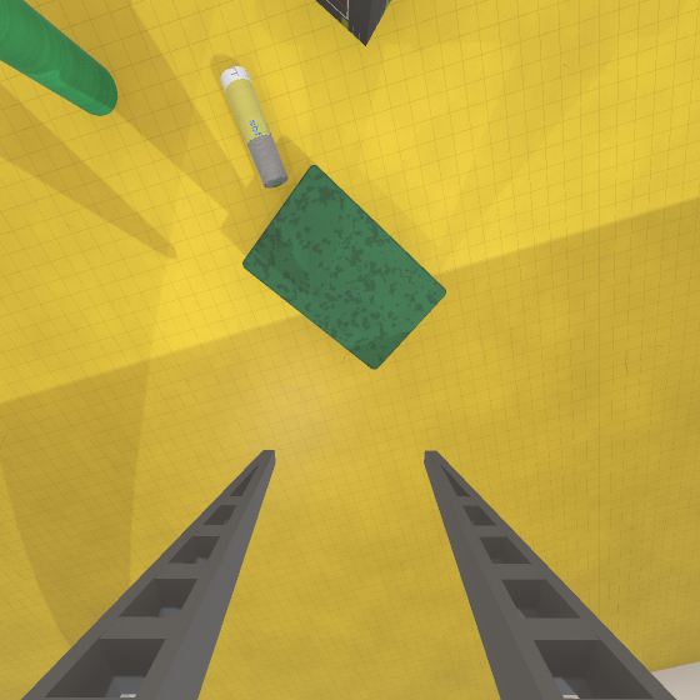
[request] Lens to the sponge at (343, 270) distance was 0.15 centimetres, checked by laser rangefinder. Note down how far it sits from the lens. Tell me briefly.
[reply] About 15.3 centimetres, going by the photo. Is 0.15 centimetres a typo?
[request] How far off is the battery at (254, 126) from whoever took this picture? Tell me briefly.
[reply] That's 14 centimetres.
